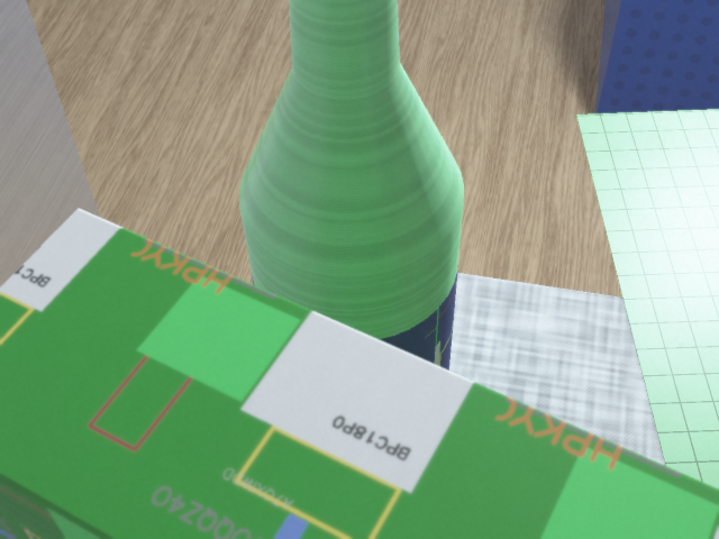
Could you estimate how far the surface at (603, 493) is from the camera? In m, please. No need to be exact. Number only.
0.15
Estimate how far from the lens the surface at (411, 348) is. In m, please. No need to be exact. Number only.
0.34
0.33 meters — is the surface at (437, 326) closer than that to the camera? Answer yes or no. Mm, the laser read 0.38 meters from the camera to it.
no
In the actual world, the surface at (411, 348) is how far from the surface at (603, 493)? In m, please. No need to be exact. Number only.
0.22
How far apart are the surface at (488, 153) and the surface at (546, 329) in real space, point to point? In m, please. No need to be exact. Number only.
1.47
